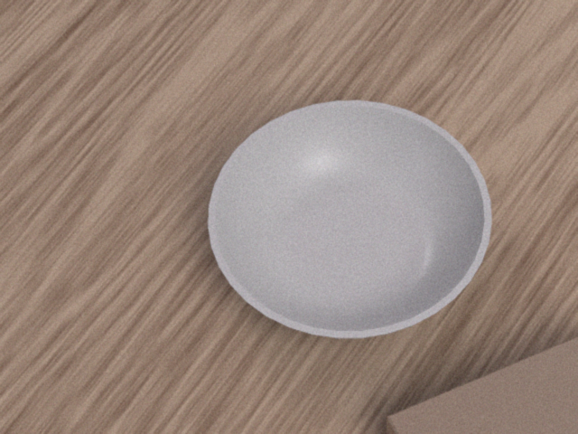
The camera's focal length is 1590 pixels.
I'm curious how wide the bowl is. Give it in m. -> 0.115 meters or so.
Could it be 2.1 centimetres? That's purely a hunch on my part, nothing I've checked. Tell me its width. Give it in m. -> Around 0.115 meters, I'd say.
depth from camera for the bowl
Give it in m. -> 0.677 meters or so.
